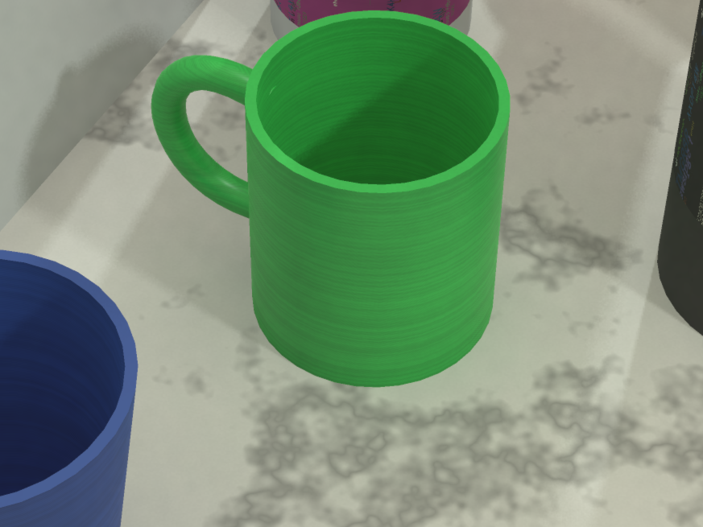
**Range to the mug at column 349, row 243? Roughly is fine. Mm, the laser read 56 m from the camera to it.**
56 m can't be right. It looks like about 56 cm.

